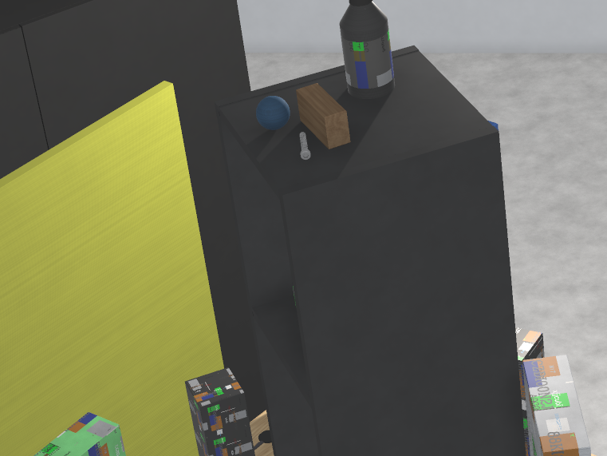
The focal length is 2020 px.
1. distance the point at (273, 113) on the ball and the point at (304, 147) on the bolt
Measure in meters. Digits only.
0.07
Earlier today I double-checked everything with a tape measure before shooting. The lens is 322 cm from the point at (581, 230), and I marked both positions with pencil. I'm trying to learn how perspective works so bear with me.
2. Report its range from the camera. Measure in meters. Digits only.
3.22
